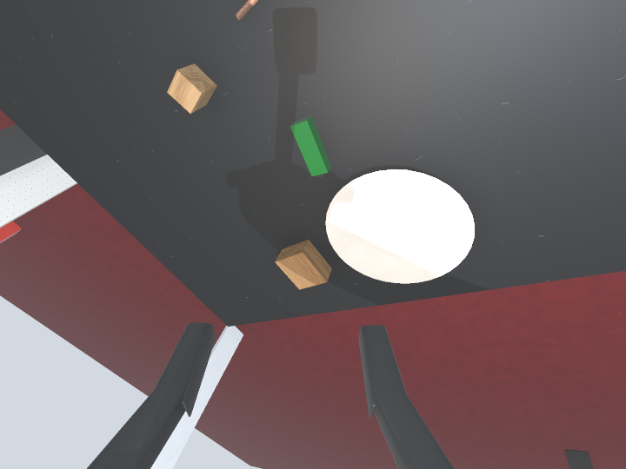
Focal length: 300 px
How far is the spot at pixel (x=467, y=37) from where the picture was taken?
It's 25.1 cm away.
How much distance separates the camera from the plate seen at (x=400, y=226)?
Depth: 38.4 cm.
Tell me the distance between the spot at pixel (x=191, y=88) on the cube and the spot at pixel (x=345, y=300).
Around 38.3 cm.
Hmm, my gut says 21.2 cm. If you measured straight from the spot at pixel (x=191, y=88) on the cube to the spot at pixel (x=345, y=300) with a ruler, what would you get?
I'd say 38.3 cm.
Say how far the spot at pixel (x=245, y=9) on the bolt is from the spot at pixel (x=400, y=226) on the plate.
Somewhere around 28.4 cm.
